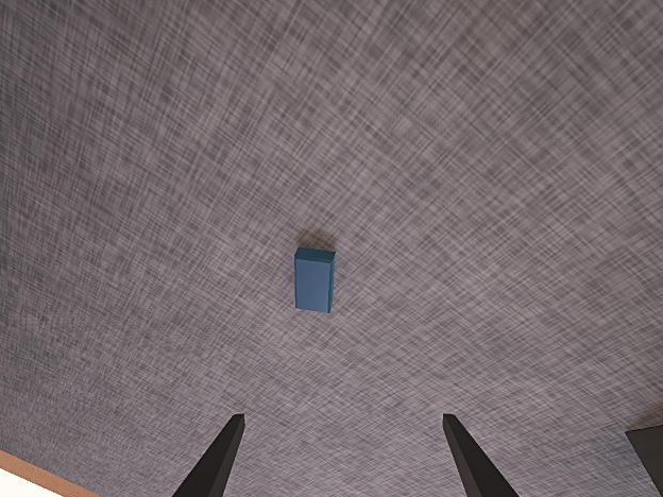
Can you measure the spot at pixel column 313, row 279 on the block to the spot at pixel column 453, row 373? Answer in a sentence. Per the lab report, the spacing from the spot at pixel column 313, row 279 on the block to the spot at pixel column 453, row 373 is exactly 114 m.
114 m can't be right. It looks like about 114 millimetres.
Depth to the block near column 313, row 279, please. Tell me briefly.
Maybe 180 millimetres.
